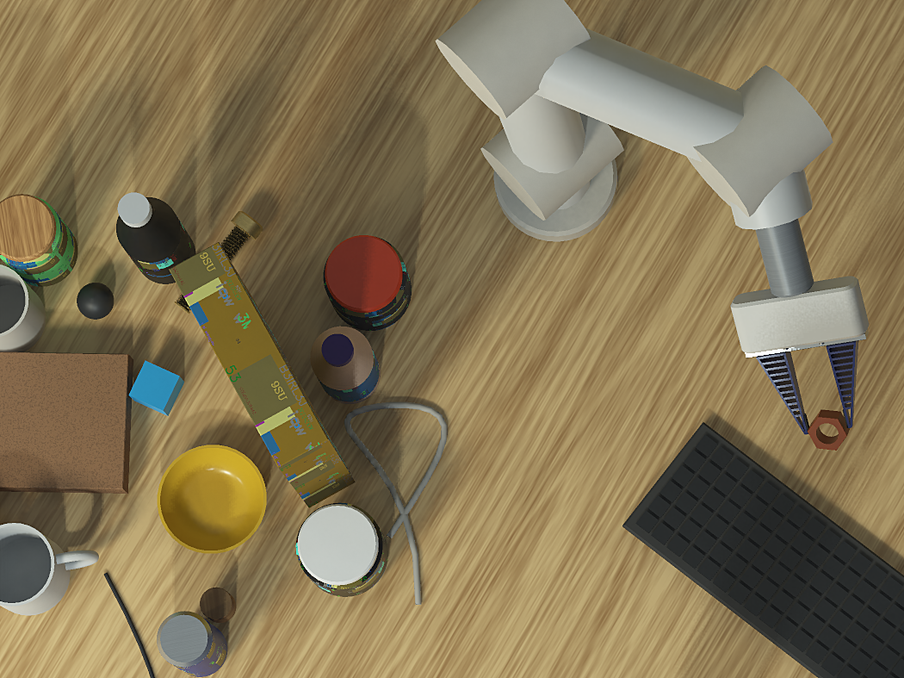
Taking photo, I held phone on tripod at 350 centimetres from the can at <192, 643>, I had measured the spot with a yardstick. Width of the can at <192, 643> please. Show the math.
Distance from the camera: about 350.0 cm (given)
Endpoints: (176, 667), (207, 621)
Size in the image = sqrt((207 - 176)^2 + (667 - 621)^2) = 55 px
Focal length: about 3680 px
Actual size = distance from the camera * size in the image / focal length = 350.0 * 55 / 3680 = 5.2 cm
